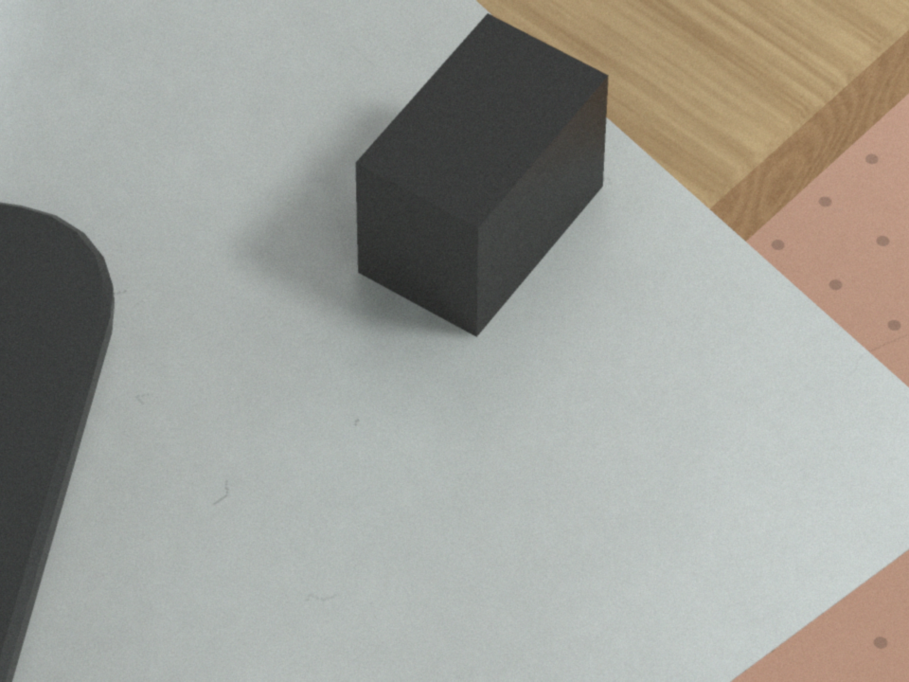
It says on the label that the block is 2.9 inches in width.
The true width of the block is 2.9 inches.
